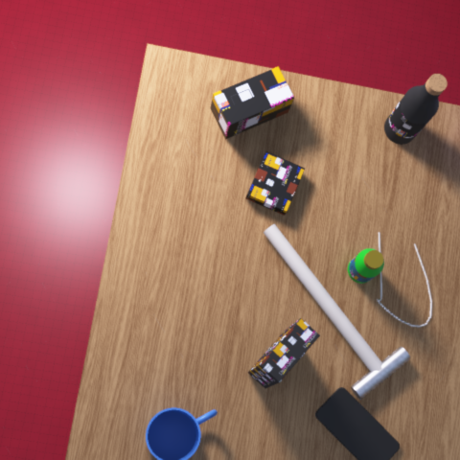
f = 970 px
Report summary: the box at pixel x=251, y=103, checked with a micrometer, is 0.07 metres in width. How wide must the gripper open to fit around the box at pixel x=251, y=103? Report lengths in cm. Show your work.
Actual span: about 7.0 cm (from the question)
No estimate is needed, so the answer is 7.0 cm.
